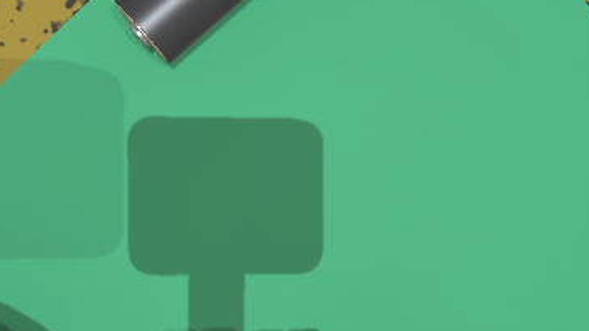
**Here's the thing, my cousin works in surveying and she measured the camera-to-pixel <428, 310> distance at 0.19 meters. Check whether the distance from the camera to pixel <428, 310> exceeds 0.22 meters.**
no

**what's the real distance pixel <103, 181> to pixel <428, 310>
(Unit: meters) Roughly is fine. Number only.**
0.08

